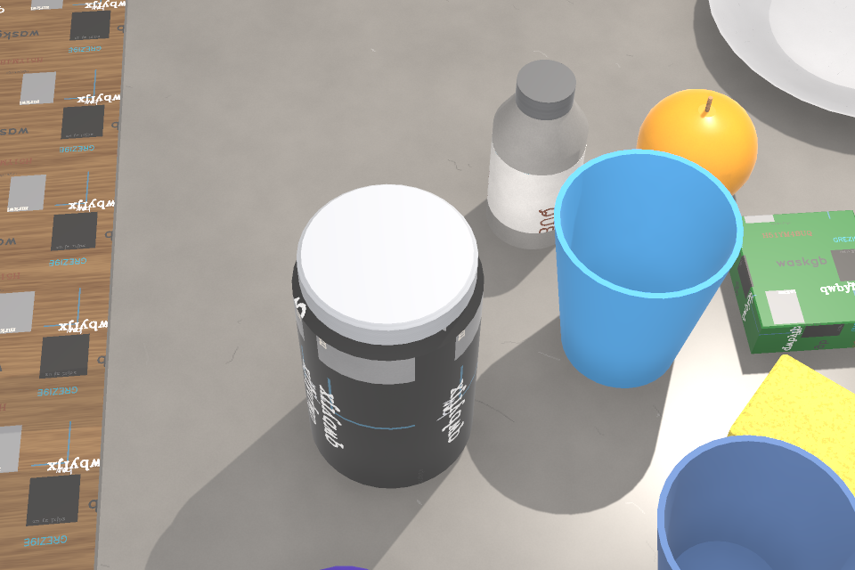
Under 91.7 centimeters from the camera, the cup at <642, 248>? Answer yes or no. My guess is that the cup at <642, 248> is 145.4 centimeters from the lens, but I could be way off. yes
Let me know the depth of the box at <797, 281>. It's about 67.3 centimeters away.
